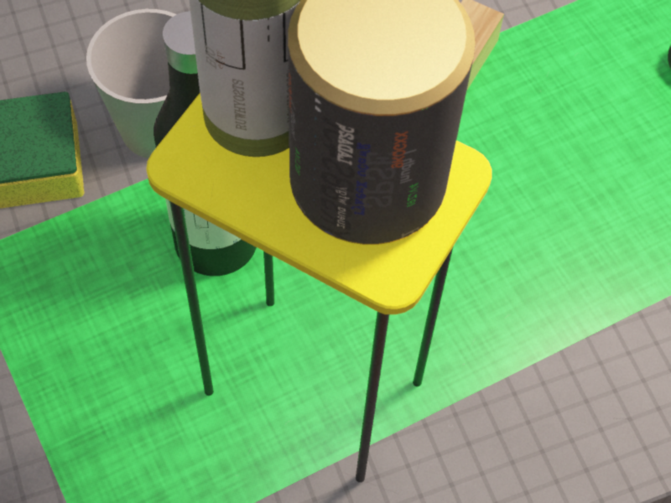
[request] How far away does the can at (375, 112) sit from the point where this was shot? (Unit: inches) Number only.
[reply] 17.9
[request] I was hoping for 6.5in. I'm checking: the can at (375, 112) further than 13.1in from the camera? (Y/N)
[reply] Y.
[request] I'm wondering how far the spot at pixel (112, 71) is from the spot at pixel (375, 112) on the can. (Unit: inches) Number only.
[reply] 17.9
